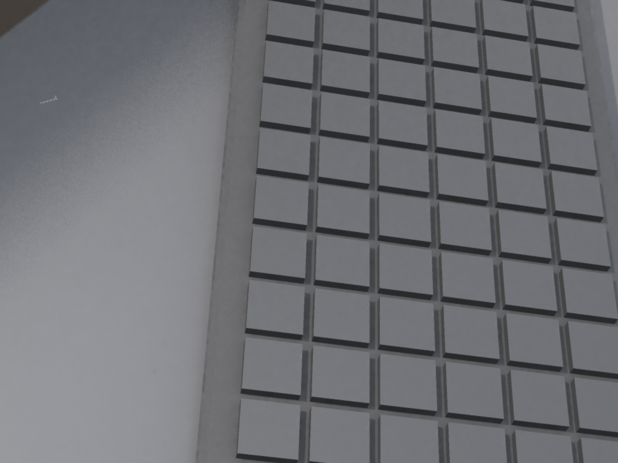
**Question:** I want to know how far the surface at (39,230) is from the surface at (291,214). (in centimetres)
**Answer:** 7.5cm

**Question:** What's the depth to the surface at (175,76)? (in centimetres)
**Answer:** 41.4cm

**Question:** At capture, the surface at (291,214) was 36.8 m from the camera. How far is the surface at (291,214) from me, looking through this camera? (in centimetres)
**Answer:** That 36.8 m doesn't fit this picture. I'd estimate 36.8cm.

